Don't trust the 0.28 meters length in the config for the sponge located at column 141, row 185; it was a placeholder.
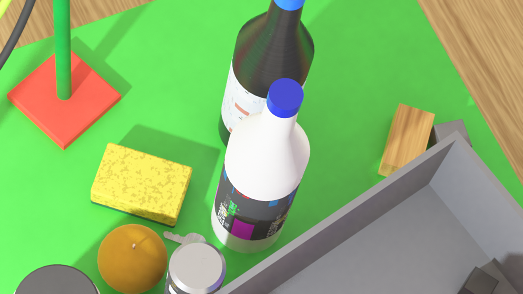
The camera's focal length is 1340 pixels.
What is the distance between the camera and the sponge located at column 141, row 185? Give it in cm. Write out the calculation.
Physical size ≈ 9.3 cm
Opposite edges: (97, 171), (184, 198)
Size in pixels = √((184 − 97)² + (198 − 171)²) = 91 px
Distance = focal length × physical size ÷ size in pixels = 1340 × 9.3 ÷ 91 = 136.9 cm
